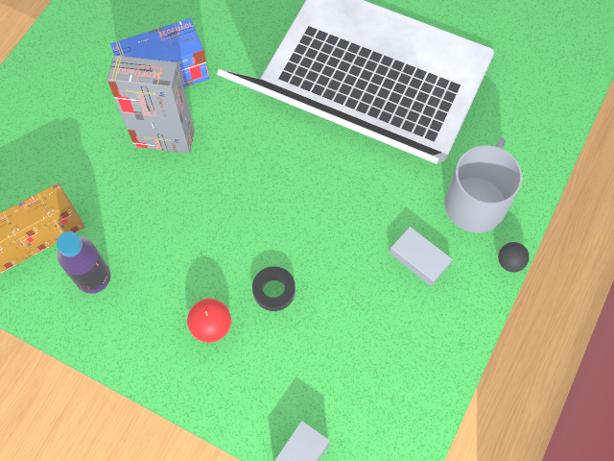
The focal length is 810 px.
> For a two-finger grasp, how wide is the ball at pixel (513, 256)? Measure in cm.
About 4.1cm
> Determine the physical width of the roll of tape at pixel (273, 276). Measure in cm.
About 5.9cm
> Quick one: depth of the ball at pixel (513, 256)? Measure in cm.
About 112.3cm
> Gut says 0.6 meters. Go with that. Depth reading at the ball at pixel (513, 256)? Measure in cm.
About 112.3cm
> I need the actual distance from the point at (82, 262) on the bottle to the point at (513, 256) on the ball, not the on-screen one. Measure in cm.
About 58.3cm
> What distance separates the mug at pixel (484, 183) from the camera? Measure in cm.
About 120.8cm
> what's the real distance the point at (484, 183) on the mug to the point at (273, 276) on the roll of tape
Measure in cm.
About 34.5cm
